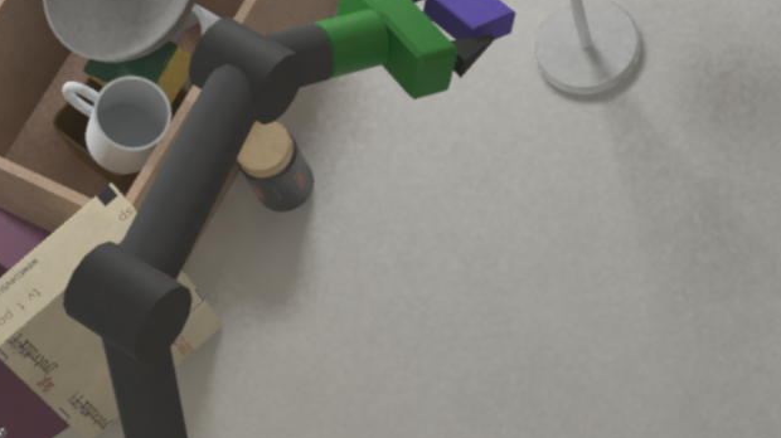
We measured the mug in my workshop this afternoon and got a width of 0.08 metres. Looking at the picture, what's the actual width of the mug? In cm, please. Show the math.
Actual size = 8.0 cm (from the question)
No estimate is needed, so the answer is 8.0 cm.
